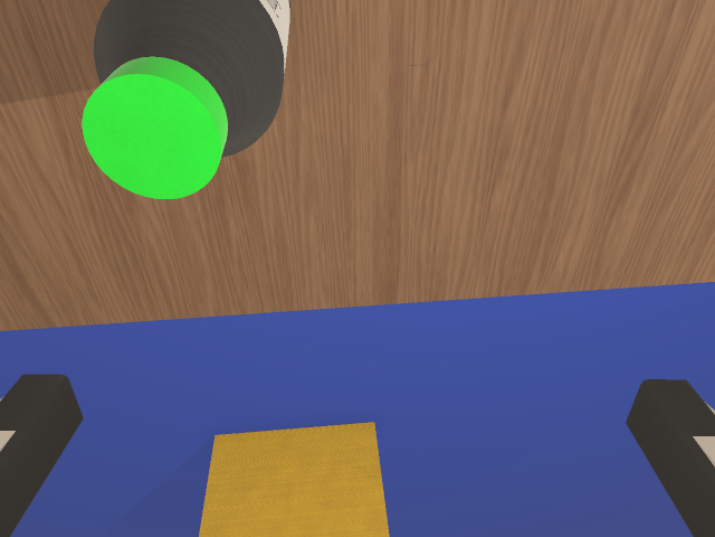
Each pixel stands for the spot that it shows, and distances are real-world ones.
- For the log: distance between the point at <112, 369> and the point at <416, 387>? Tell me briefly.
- It comes to 0.955m.
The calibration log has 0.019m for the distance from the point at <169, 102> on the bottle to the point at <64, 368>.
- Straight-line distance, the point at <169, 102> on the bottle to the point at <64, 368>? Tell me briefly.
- That 0.019m doesn't fit this picture. I'd estimate 1.64m.
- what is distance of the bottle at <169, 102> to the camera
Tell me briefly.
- About 0.109m.
